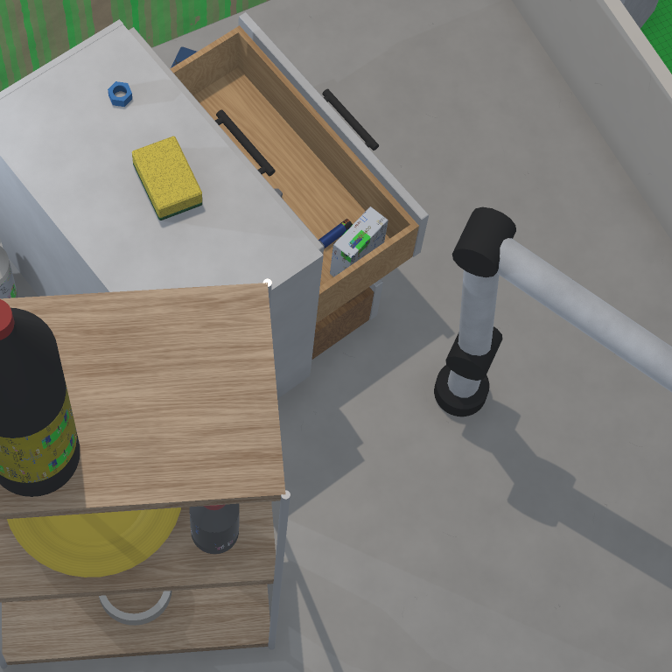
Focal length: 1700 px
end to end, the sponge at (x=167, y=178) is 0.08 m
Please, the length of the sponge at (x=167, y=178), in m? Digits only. 0.08
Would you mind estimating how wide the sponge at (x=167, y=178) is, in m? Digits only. 0.05
